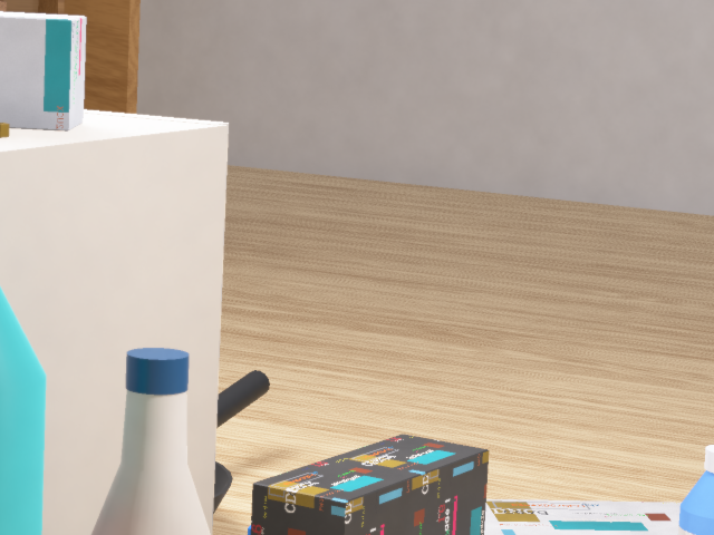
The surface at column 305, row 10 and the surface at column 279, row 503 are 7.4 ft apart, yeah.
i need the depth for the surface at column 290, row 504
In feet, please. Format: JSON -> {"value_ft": 3.5}
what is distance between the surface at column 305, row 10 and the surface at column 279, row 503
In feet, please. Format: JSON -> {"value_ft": 7.4}
